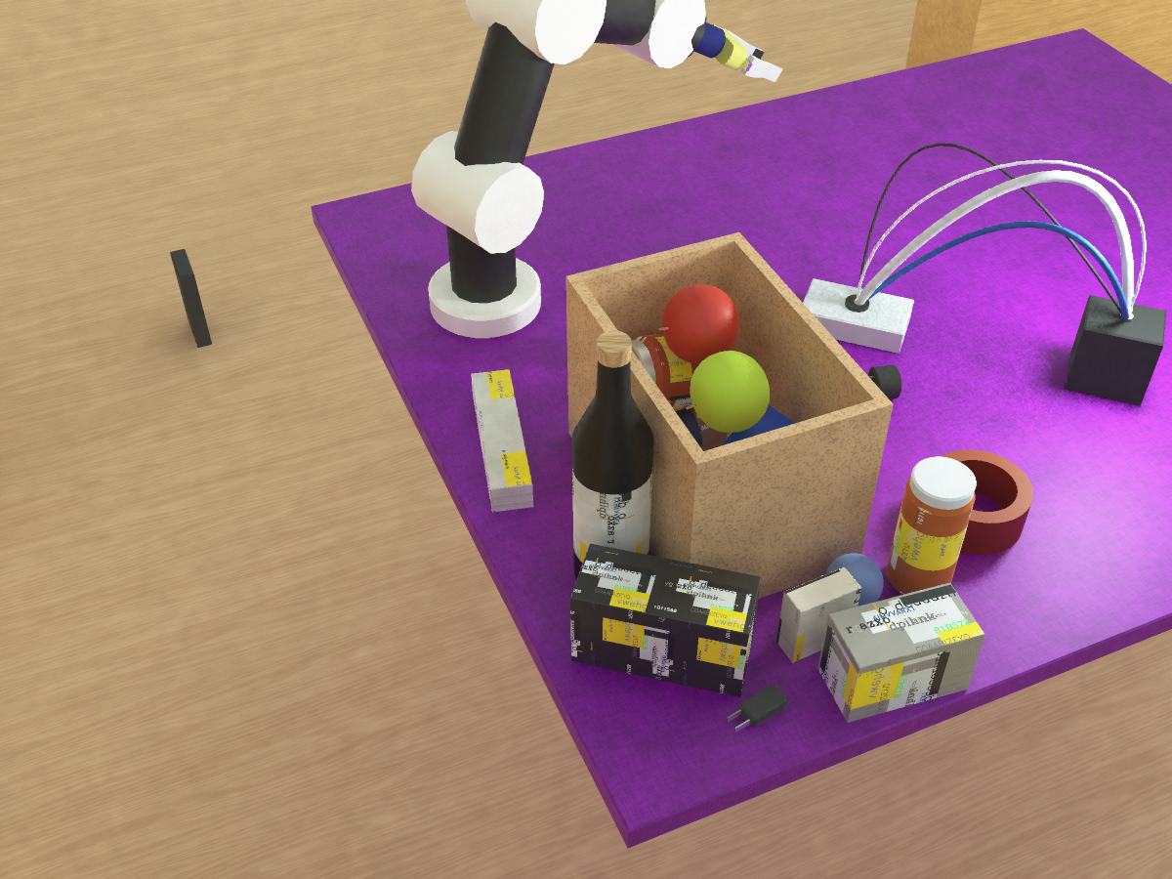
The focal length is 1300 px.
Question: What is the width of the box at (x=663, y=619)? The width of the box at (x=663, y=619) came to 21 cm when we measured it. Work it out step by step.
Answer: Physical size = 21.0 cm (given)
Answer: 21.0 cm
